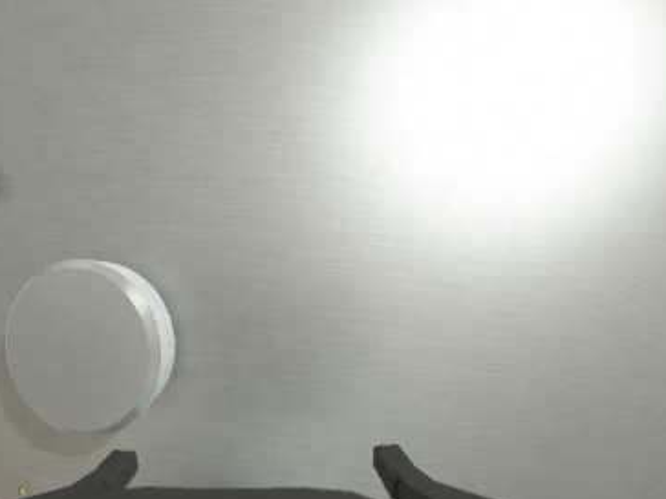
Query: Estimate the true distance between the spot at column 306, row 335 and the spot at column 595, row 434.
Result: Approximately 208 mm.
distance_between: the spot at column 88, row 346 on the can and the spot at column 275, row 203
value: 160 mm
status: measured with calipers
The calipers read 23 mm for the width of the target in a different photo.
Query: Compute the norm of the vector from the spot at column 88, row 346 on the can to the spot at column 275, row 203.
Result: It comes to 160 mm.
